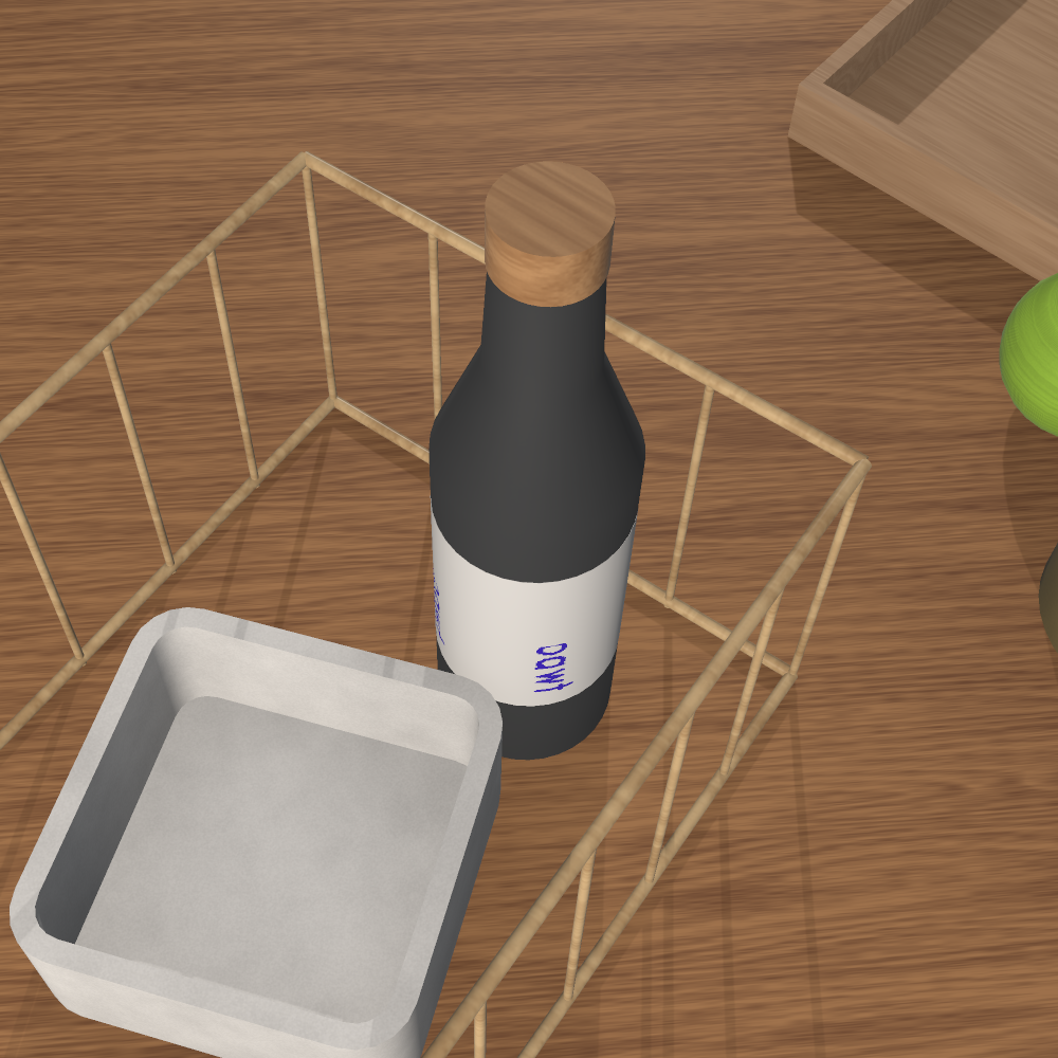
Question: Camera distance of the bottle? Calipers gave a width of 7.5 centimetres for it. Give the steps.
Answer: Physical size = 7.5 cm, as given
Opposite edges: (430, 460), (644, 460)
Size in pixels = 644 - 430 = 214 px
Focal length ≈ 1640 px
Depth = focal length × physical size / size in pixels = 1640 × 7.5 / 214 = 57.5 cm
